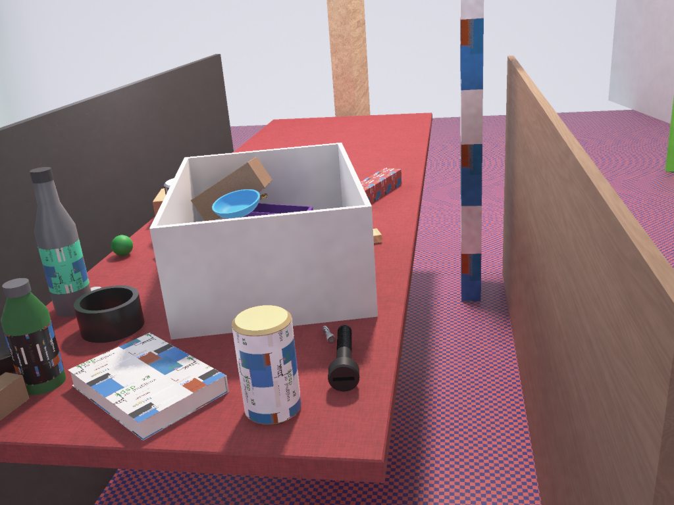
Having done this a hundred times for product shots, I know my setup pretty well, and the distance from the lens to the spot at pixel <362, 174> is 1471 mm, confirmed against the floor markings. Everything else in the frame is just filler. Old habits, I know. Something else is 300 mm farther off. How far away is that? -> 1771 mm
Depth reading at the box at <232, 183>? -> 993 mm
